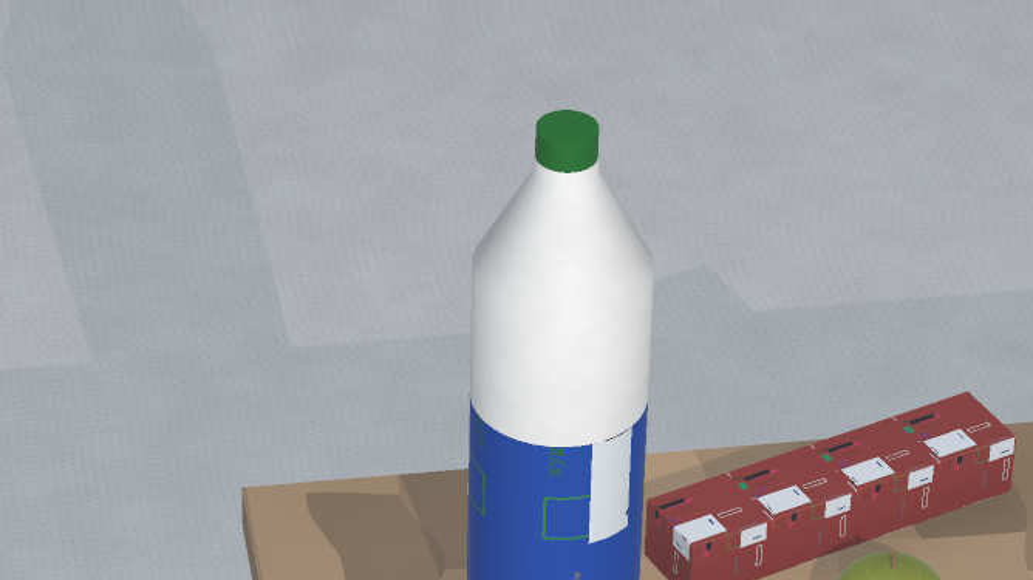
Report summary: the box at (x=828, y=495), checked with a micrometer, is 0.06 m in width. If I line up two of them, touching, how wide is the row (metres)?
0.12 m
